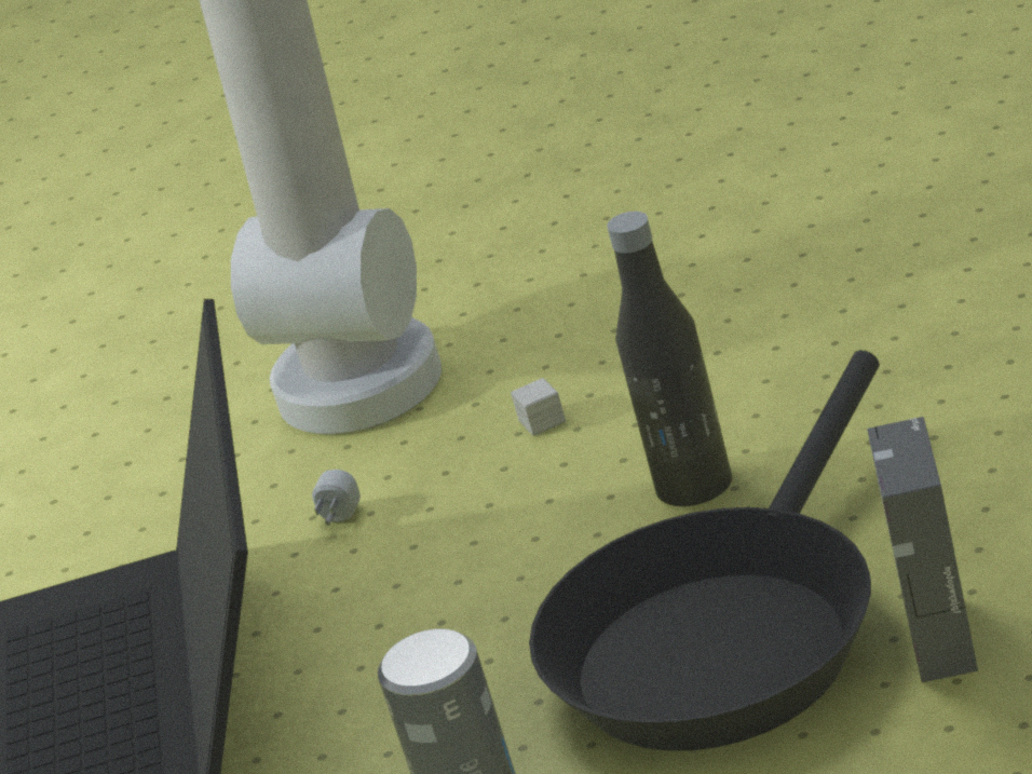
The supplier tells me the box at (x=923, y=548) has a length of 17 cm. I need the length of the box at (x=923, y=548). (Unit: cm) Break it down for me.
Real size: about 17.0 cm (your figure)
Answer: 17.0 cm
